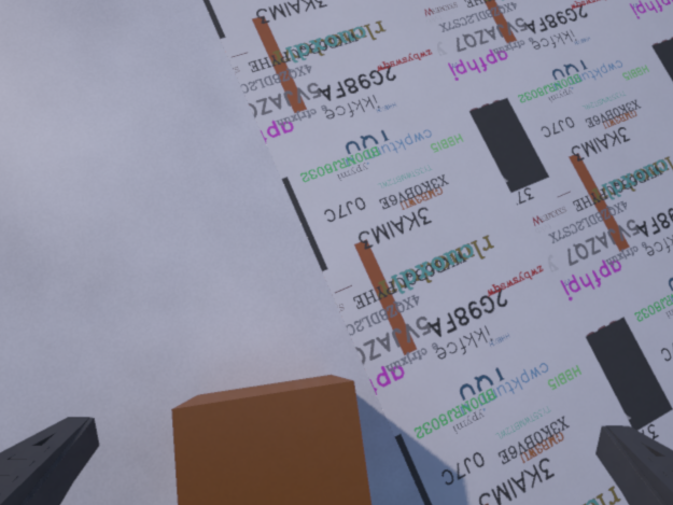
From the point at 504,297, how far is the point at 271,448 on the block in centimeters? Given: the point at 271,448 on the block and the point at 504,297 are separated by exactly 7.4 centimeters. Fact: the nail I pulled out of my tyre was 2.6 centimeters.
7.4 centimeters.

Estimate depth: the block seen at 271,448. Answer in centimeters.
Approximately 7.9 centimeters.

